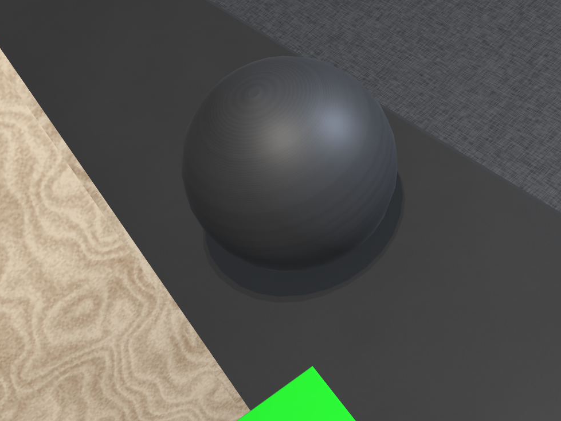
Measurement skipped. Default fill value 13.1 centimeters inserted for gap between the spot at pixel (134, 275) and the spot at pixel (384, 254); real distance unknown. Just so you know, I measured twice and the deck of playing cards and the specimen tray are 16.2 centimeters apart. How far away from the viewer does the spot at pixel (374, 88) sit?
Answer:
158.8 centimeters
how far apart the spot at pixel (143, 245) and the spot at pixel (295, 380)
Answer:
12.5 centimeters
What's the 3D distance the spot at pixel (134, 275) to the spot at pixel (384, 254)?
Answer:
12.2 centimeters
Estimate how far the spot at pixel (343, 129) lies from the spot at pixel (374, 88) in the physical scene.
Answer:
118.3 centimeters
